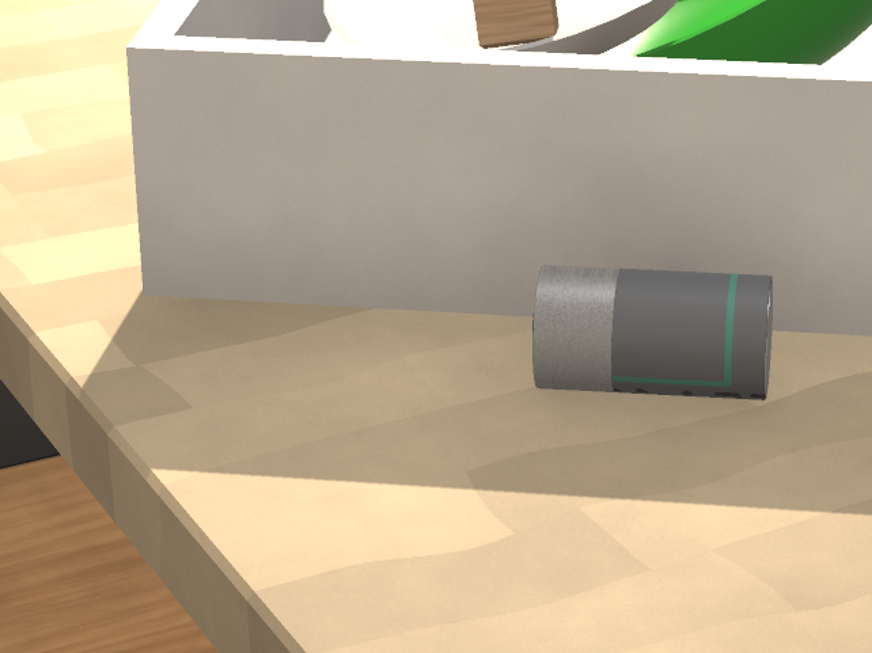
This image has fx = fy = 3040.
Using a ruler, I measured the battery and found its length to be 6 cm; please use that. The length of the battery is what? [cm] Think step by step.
Actual size = 6.0 cm (from the question)
No estimate is needed, so the answer is 6.0 cm.
